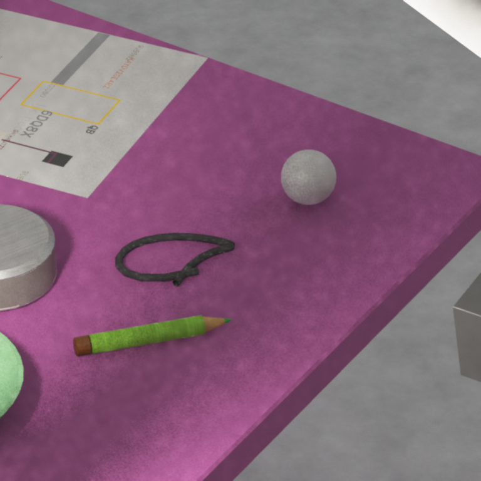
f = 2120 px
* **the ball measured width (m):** 0.04
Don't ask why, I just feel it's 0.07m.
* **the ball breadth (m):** 0.04
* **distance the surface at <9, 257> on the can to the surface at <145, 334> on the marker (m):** 0.11
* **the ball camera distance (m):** 1.51
